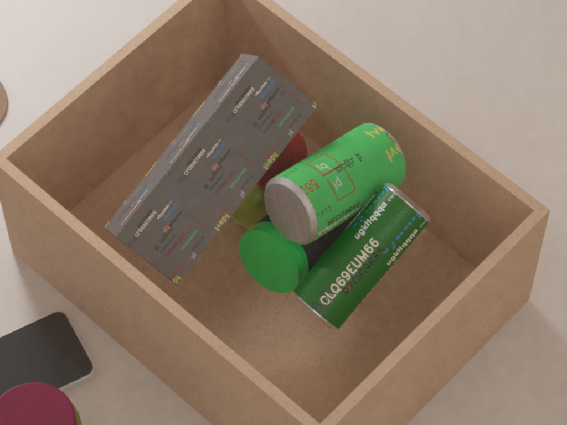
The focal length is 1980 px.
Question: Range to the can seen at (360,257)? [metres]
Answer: 1.74

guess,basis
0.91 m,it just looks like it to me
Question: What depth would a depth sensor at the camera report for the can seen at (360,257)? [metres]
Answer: 1.74

